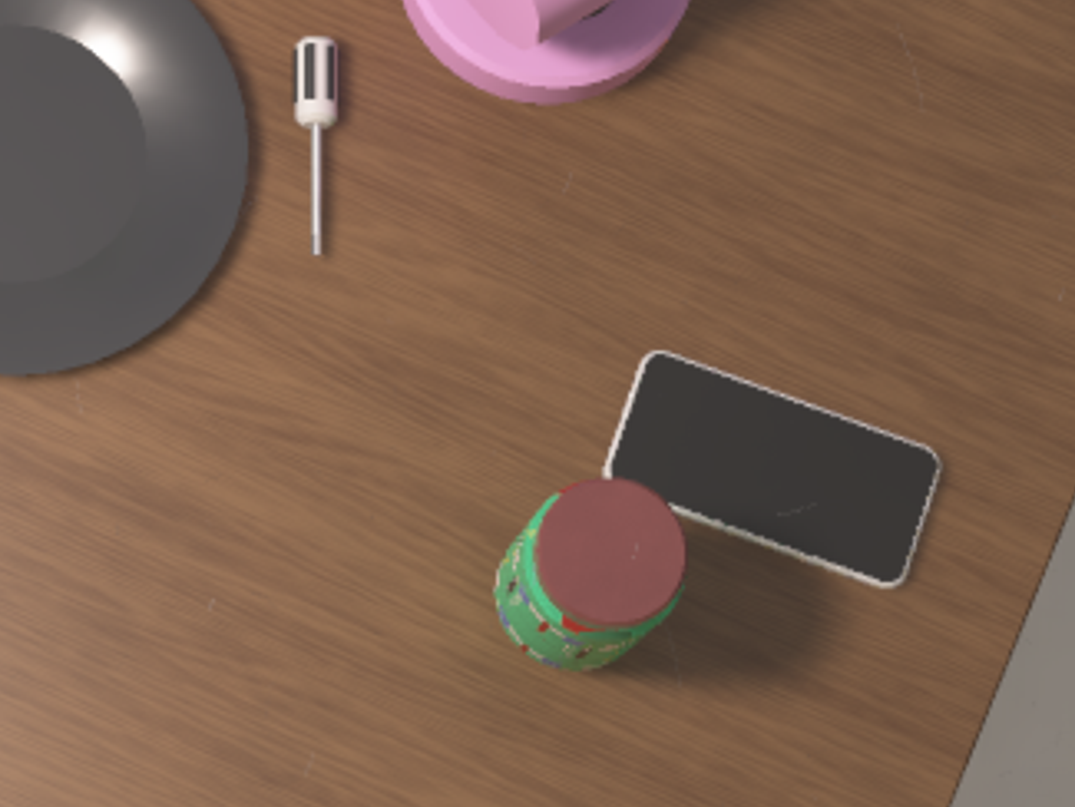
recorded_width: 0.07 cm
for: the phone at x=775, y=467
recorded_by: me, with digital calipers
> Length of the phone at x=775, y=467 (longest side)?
That's around 0.15 meters.
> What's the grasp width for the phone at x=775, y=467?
That 0.07 cm doesn't fit this picture. I'd estimate 0.07 meters.
